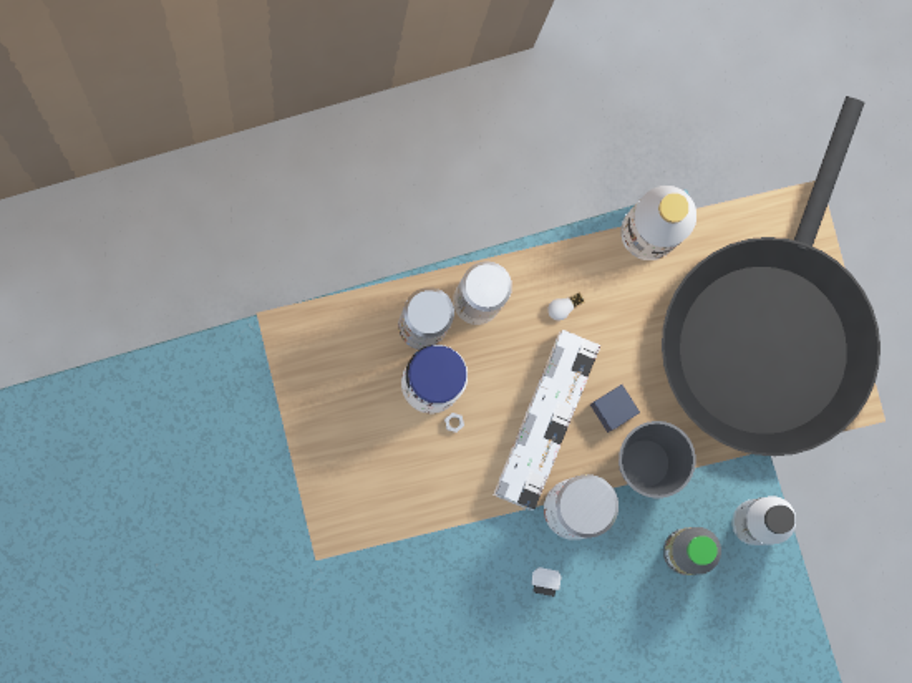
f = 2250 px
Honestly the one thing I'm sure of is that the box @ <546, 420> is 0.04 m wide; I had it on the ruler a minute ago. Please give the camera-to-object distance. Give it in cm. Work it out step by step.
True span ≈ 4.0 cm (your figure)
Endpoints: (528, 412), (566, 428)
Span in pixels = √((566 − 528)² + (428 − 412)²) = 41 px
Distance from the camera = focal length × true span / span in pixels = 2250 × 4.0 / 41 = 219.5 cm
